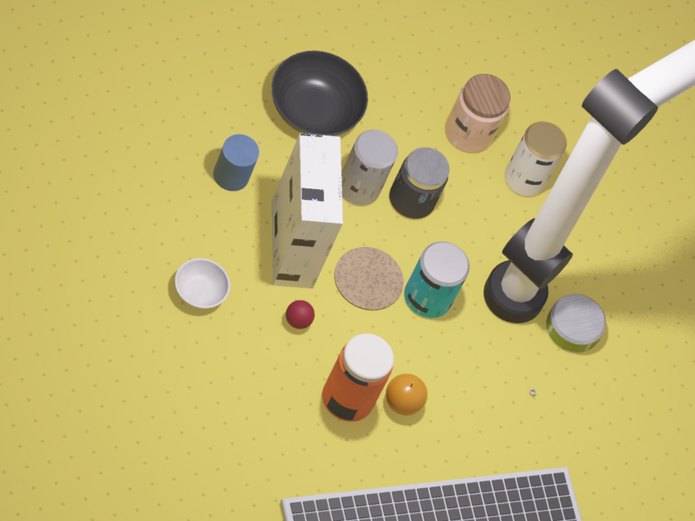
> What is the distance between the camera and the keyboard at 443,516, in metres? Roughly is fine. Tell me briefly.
Close to 5.1 meters.
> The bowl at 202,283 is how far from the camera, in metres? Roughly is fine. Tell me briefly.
I'd estimate 5.2 meters.
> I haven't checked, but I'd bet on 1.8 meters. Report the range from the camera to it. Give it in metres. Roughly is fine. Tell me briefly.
The depth is 5.2 meters.
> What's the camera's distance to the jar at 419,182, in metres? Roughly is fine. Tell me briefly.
It's roughly 5.3 meters from the lens.
